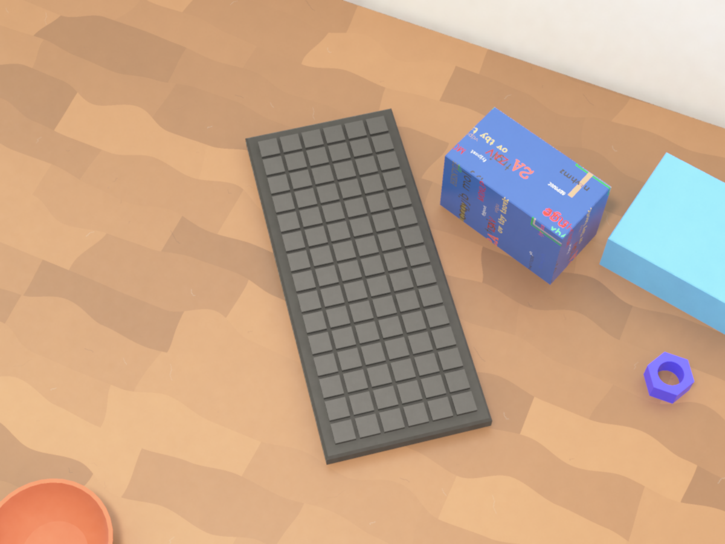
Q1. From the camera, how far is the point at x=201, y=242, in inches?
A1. 41.4 in

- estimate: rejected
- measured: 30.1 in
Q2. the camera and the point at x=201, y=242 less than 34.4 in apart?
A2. yes

